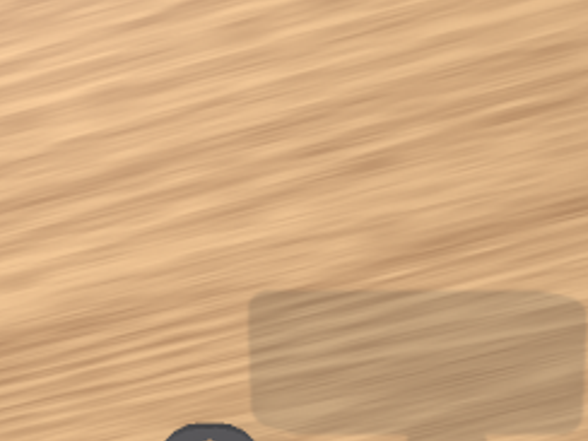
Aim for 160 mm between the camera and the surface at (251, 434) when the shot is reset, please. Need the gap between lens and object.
It's 184 mm away.
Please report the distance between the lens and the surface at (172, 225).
The camera is 176 mm from the surface at (172, 225).
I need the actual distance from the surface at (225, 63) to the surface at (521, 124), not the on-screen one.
Around 61 mm, point to point.
